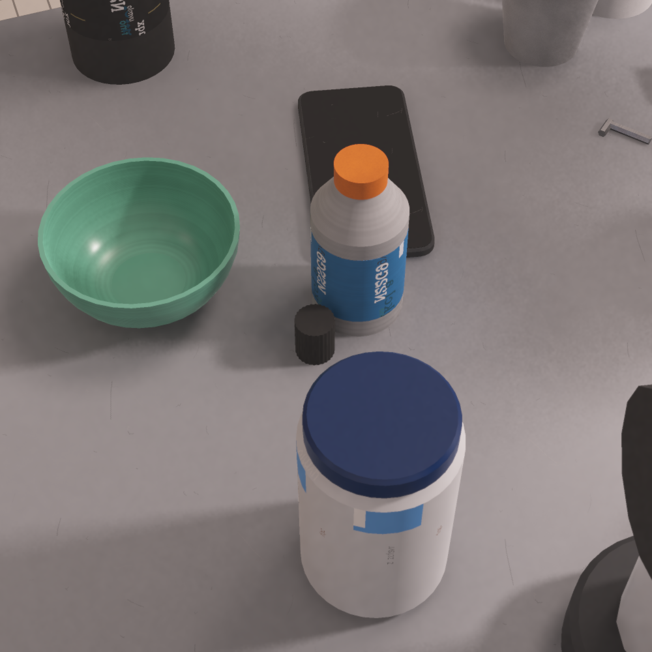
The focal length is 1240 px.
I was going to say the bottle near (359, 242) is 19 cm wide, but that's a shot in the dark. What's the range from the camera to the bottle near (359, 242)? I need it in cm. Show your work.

Actual span ≈ 5.5 cm
Edge pixels: (310, 240), (407, 240)
Apparent span = 407 − 310 = 97 px
Distance = focal length × actual span ÷ apparent span = 1240 × 5.5 ÷ 97 = 70.3 cm
